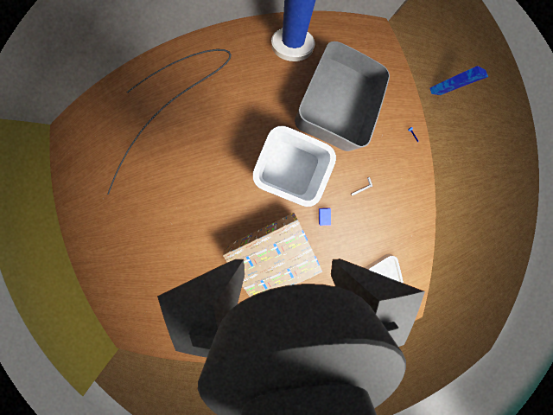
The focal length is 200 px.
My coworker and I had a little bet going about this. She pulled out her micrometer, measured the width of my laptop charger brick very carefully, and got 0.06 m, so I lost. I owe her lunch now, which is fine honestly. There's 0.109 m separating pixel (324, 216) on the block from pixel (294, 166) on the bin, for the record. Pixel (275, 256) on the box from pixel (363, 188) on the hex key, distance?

Roughly 0.213 m.

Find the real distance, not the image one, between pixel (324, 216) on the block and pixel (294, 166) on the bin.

0.109 m.

